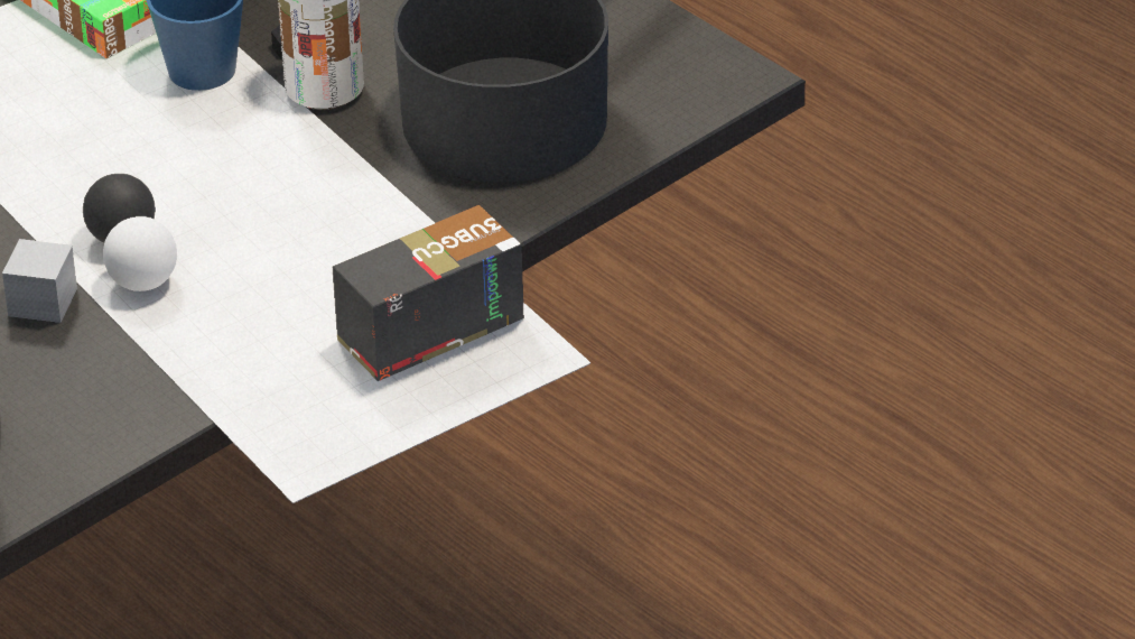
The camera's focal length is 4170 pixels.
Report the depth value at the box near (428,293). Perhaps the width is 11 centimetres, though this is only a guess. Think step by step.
Physical size ≈ 9.1 cm
Edges: (405, 235), (452, 348)
Apparent size = √((452 - 405)² + (348 - 235)²) = 122 px
Distance = focal length · physical size / apparent size = 4170 · 9.1 / 122 = 311.0 cm
